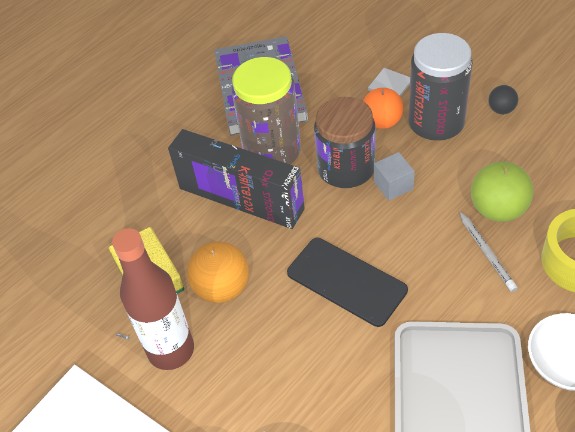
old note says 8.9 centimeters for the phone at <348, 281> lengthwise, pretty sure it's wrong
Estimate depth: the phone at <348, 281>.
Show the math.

Real size ~ 14.8 cm
Edge pixels: (300, 253), (396, 308)
Size in pixels = sqrt((396 - 300)**2 + (308 - 253)**2) = 111 px
Focal length ~ 820 px
Distance from the camera = focal length * real size / size in pixels = 820 * 14.8 / 111 = 109.3 cm
